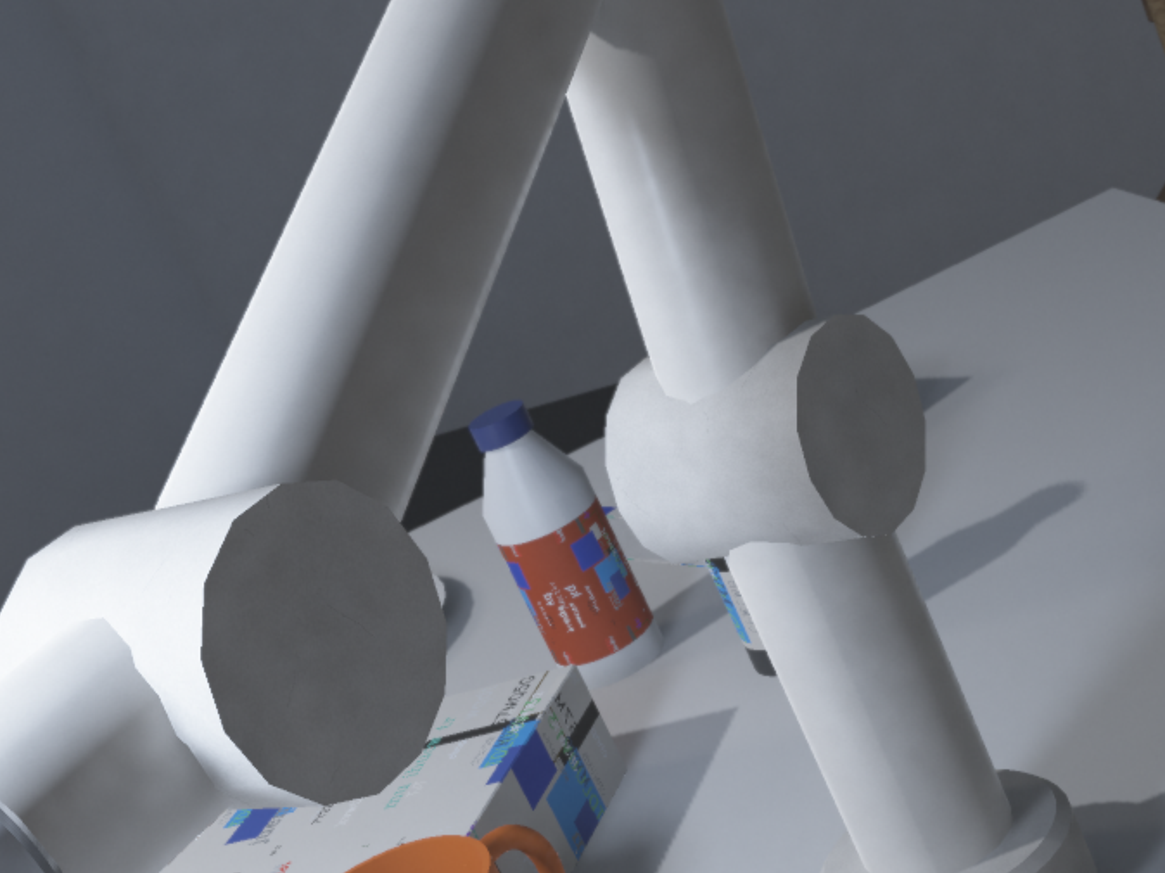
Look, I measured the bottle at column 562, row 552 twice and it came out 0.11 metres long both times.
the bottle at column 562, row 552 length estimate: 0.11 metres
